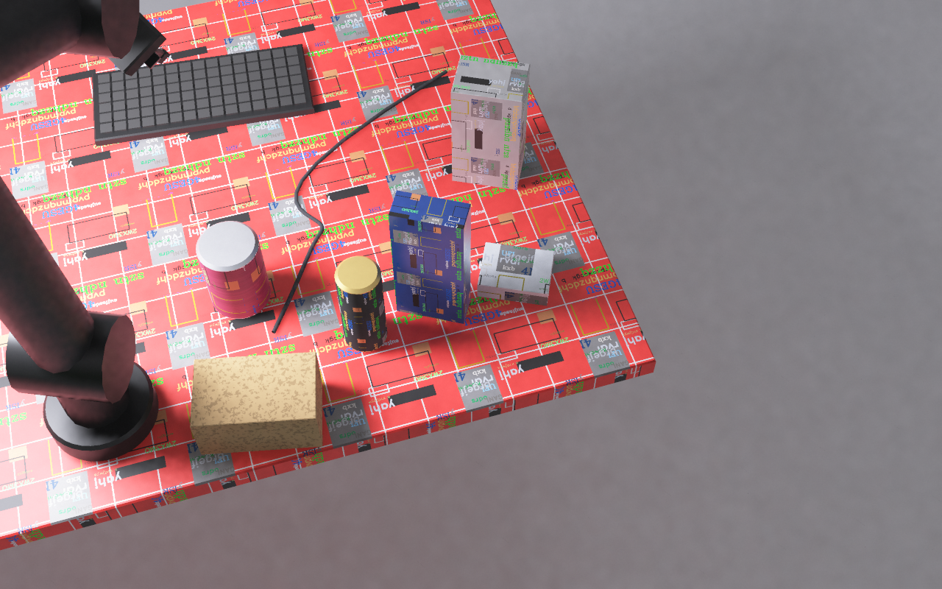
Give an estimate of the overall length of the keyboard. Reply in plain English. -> I make the keyboard about 0.3 metres.
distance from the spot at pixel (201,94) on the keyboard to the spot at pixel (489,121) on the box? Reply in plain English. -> Approximately 0.44 metres.
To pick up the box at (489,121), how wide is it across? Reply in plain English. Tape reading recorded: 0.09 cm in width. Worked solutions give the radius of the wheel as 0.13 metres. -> Roughly 0.09 metres. The 0.09 cm figure must have the wrong number or unit.
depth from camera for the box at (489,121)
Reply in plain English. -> That's 1.47 metres.
